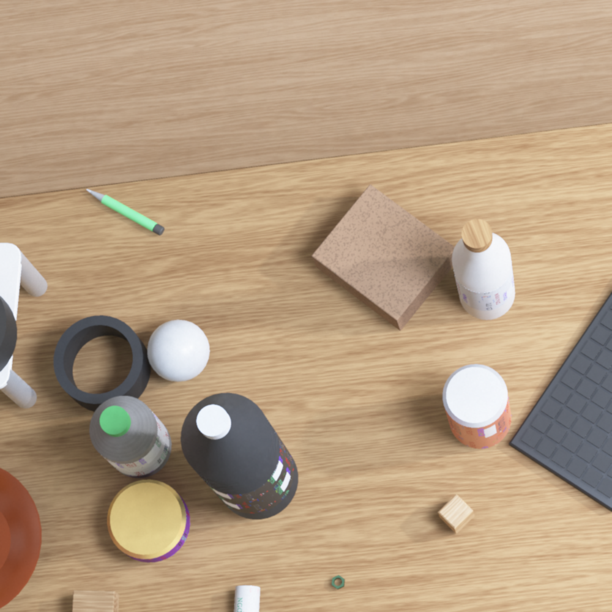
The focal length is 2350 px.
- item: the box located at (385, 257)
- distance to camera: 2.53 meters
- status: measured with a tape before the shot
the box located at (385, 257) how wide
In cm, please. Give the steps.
Depth = 253.0 cm (as stated)
Edges: (339, 222), (431, 292)
Size in pixels = sqrt((431 - 339)^2 + (292 - 222)^2) = 116 px
Physical size = depth * size in pixels / focal length = 253.0 * 116 / 2350 = 12.5 cm
